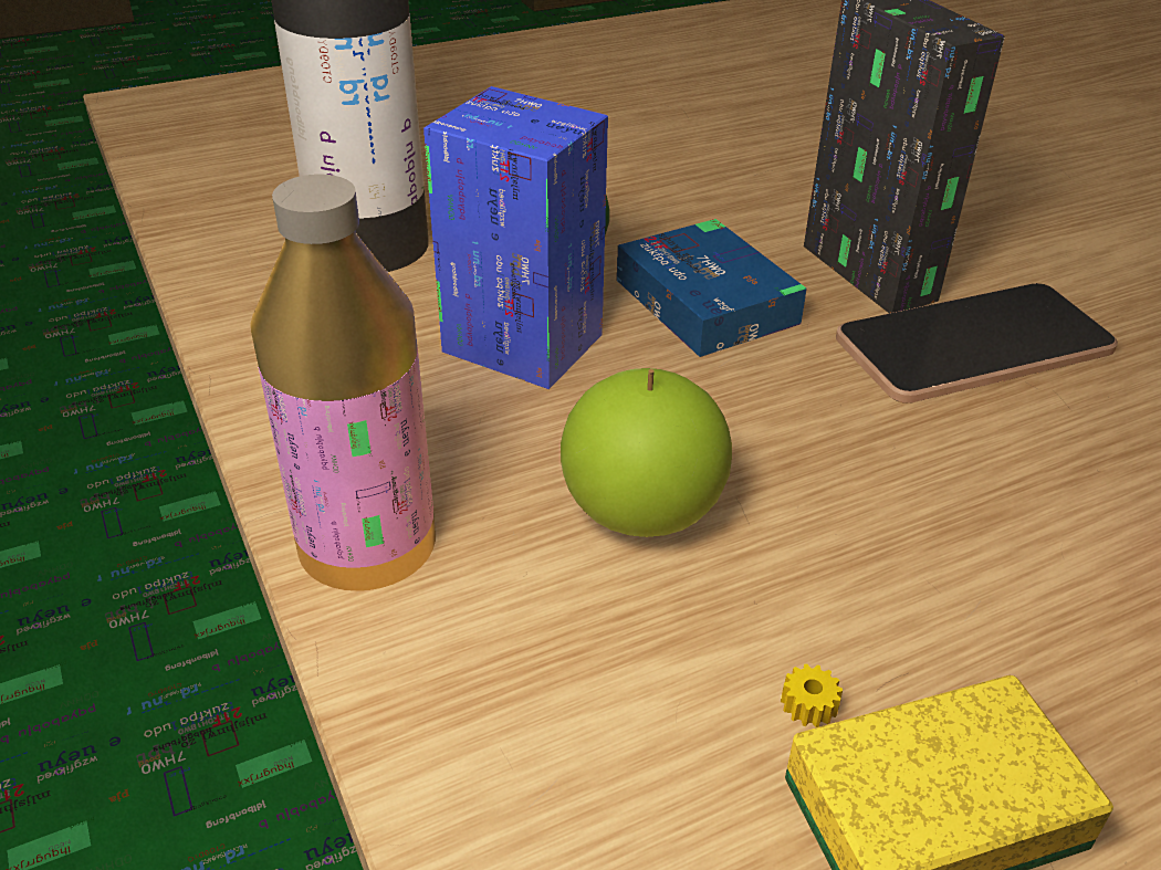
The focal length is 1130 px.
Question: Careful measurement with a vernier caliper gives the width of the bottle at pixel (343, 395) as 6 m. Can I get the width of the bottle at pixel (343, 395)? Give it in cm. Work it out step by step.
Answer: 6 m can't be right, so I'll go by the picture.
Distance ≈ 45.1 cm
Opposite edges: (264, 397), (418, 366)
Span in the image = √((418 - 264)² + (397 - 366)²) = 157 px
Physical span = distance · span in the image / focal length = 45.1 · 157 / 1130 = 6.3 cm
